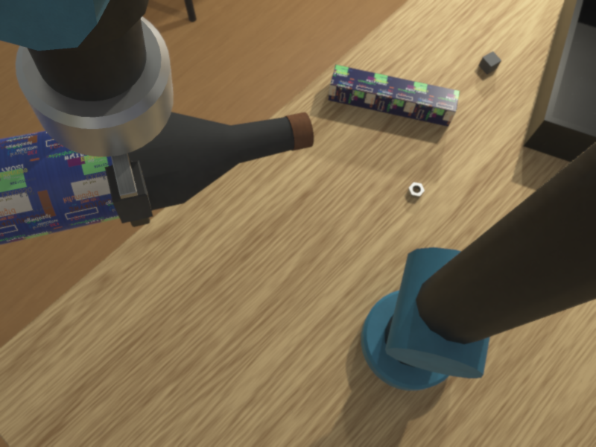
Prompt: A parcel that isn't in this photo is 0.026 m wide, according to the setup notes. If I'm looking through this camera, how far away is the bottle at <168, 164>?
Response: 0.408 m

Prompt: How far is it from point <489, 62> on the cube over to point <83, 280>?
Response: 0.68 m

